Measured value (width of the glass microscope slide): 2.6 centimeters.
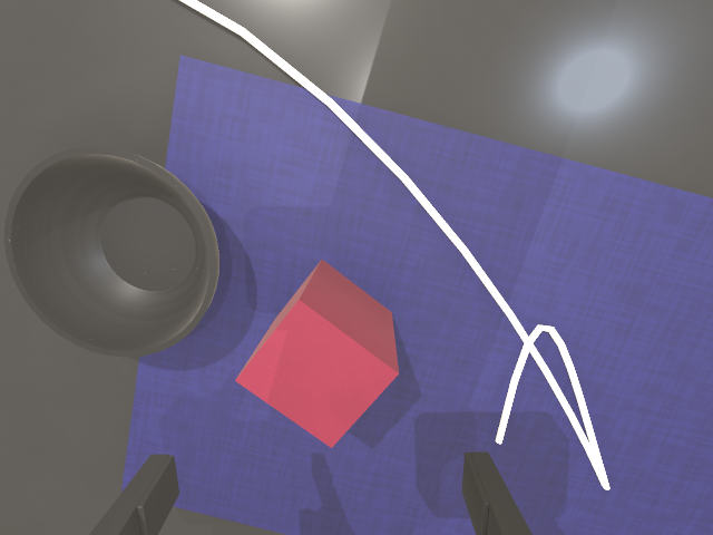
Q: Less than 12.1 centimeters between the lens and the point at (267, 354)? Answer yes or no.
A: No
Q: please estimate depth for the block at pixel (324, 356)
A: 14.9 centimeters
